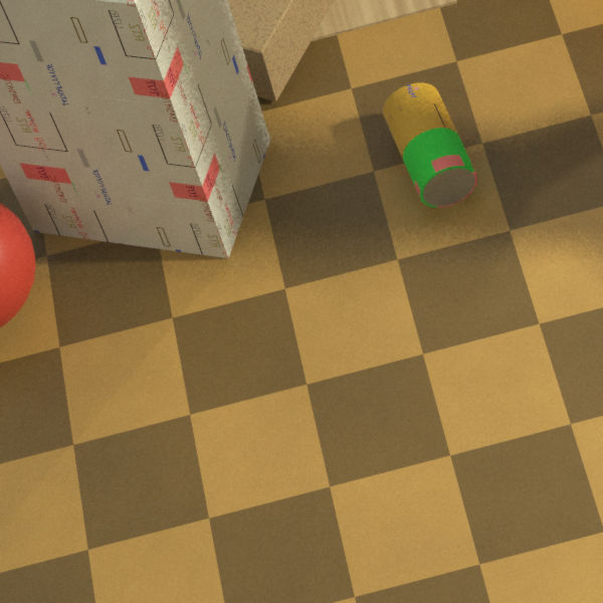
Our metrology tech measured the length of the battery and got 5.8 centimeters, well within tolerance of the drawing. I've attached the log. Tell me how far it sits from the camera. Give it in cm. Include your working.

Physical span ~ 5.8 cm (as stated)
Opposite edges: (403, 88), (456, 203)
Span in pixels = sqrt((456 - 403)**2 + (203 - 88)**2) = 127 px
Focal length ~ 1940 px
Distance from the camera = focal length * physical span / span in pixels = 1940 * 5.8 / 127 = 88.6 cm
